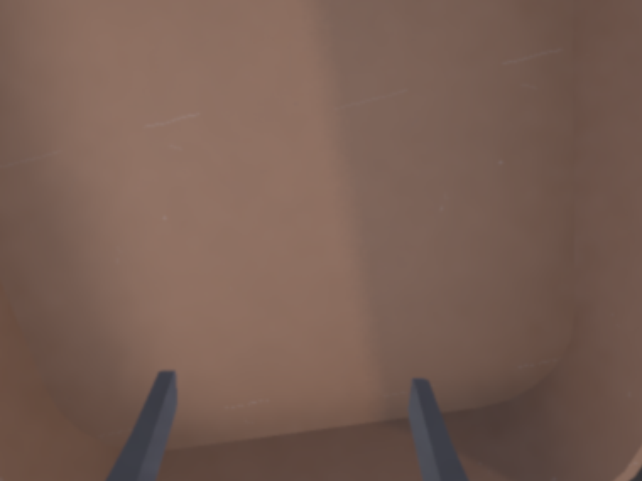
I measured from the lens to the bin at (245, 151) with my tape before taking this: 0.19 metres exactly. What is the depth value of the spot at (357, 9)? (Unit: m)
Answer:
0.173 metres
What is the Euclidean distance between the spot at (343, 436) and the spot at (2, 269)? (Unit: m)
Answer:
0.139 metres
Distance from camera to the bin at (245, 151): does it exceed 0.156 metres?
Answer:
yes
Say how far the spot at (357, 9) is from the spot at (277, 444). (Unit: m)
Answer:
0.161 metres
